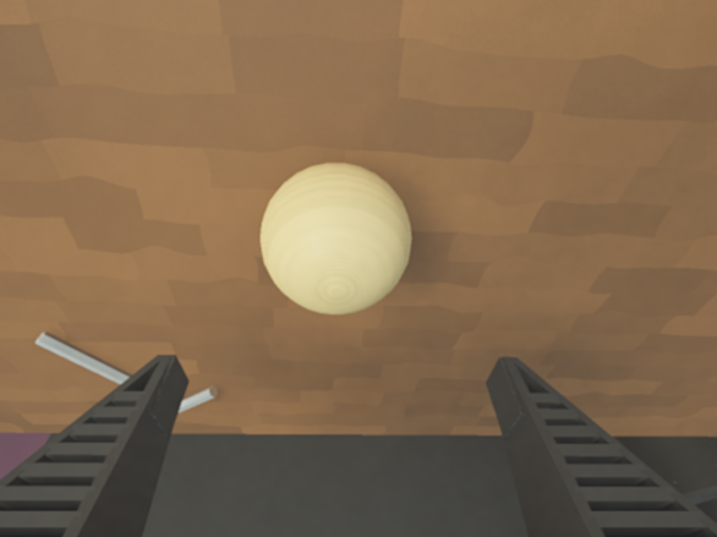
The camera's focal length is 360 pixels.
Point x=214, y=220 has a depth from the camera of 12.2 cm.
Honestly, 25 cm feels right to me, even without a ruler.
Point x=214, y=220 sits 12.2 cm from the camera.
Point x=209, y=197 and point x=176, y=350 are 9 cm apart.
